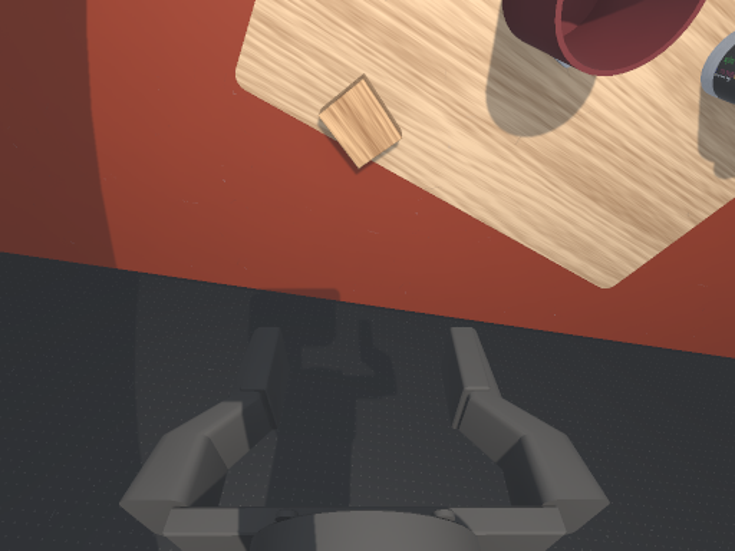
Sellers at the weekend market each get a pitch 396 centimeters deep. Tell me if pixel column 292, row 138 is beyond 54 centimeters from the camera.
nope
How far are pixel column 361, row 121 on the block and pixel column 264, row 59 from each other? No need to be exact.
about 10 centimeters
